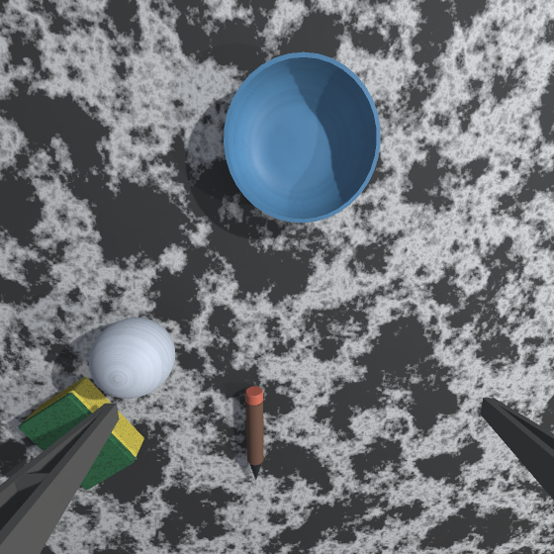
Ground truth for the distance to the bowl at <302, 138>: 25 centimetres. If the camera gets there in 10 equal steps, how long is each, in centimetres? Going by the figure you gave, it's 2.5 centimetres.
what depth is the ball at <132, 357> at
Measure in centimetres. Depth: 23 centimetres.
